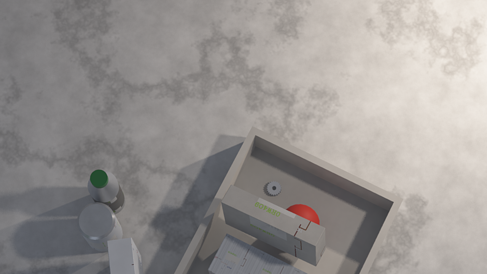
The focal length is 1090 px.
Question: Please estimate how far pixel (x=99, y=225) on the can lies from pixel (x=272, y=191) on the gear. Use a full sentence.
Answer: A straight line from pixel (x=99, y=225) on the can to pixel (x=272, y=191) on the gear would be 0.33 m long.

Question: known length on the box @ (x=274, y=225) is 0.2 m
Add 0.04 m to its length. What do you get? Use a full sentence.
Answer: That comes to 0.24 m.

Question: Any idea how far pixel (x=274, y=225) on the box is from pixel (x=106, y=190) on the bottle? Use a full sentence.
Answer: The Euclidean distance from pixel (x=274, y=225) on the box to pixel (x=106, y=190) on the bottle measures 0.3 m.

